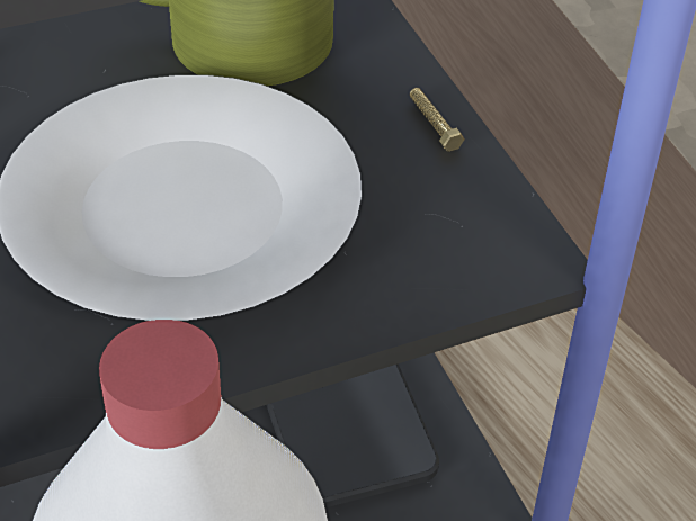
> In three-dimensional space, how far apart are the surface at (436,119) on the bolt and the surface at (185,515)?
10.8 in.
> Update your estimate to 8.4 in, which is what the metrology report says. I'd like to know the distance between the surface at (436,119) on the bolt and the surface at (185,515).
8.4 in.
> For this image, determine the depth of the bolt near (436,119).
17.4 in.
